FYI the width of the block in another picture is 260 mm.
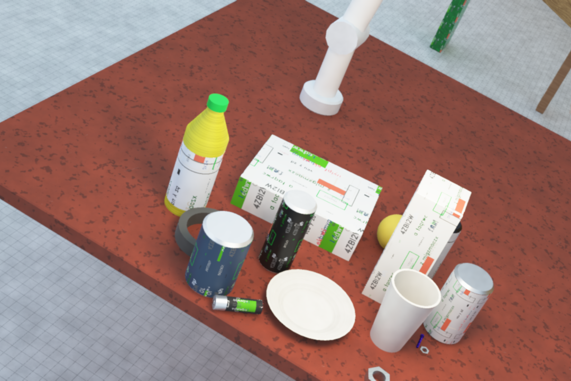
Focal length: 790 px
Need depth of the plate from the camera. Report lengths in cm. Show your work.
Actual size ≈ 14.0 cm
Endpoints: (268, 283), (353, 325)
Size in pixels = √((353 - 268)² + (325 - 283)²) = 95 px
Depth = focal length × actual size / size in pixels = 790 × 14.0 / 95 = 116.4 cm
